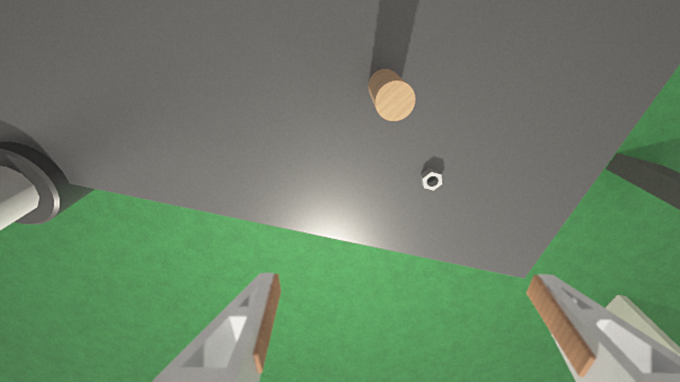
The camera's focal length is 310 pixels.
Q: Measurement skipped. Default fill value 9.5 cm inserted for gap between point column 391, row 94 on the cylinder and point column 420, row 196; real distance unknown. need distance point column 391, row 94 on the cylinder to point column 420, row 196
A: My estimate is 14.9 cm.
